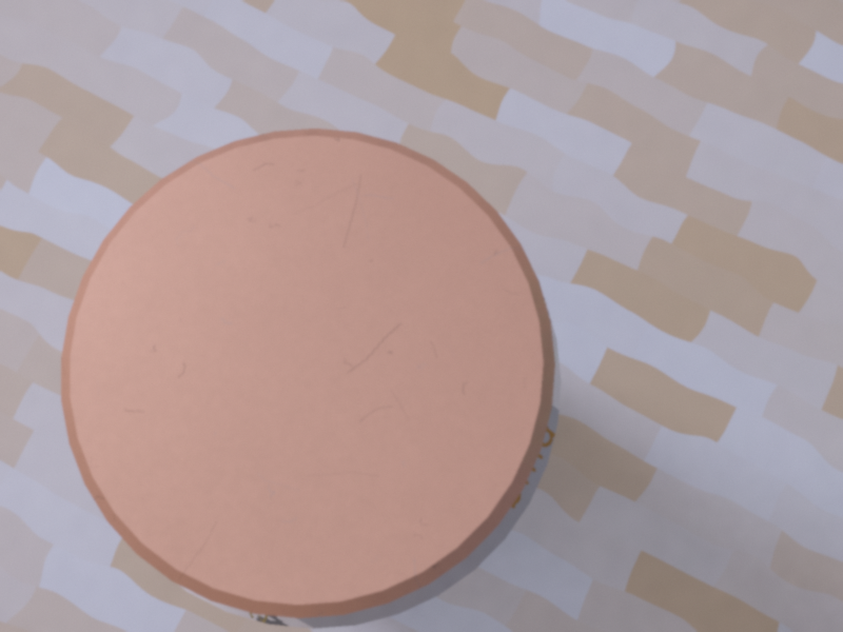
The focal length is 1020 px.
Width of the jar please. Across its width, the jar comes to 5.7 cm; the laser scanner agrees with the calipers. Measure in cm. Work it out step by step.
True size ≈ 5.7 cm (given)
There's nothing to calculate: the width is 5.7 cm.
